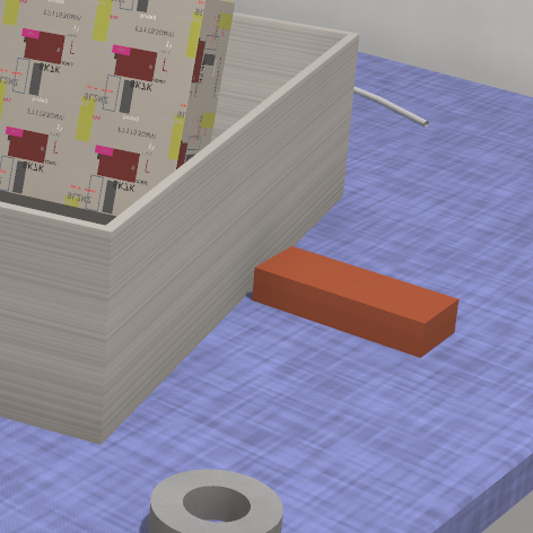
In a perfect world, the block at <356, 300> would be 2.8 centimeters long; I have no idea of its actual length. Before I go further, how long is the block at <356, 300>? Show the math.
Distance ≈ 106.2 cm
Edges: (254, 269), (454, 333)
Span in the image = √((454 − 254)² + (333 − 269)²) = 210 px
Focal length ≈ 1770 px
Actual span = distance × span in the image / focal length = 106.2 × 210 / 1770 = 12.6 cm
